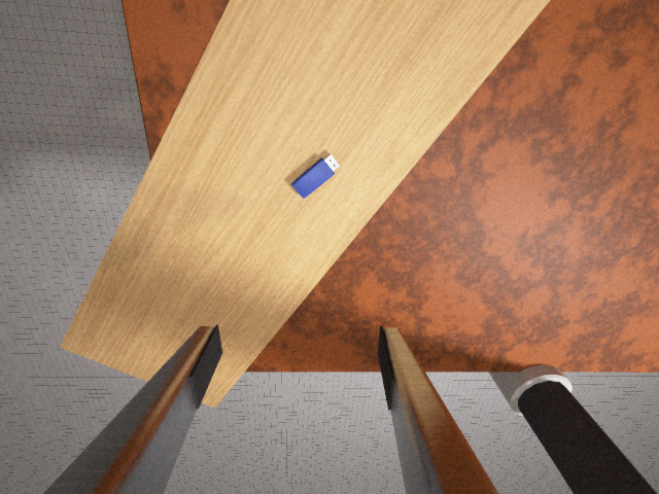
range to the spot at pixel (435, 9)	265 mm
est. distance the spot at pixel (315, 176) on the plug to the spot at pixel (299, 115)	57 mm
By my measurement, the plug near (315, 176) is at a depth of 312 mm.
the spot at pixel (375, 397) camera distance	1679 mm
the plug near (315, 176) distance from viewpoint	312 mm
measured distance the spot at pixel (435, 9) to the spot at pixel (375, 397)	1739 mm
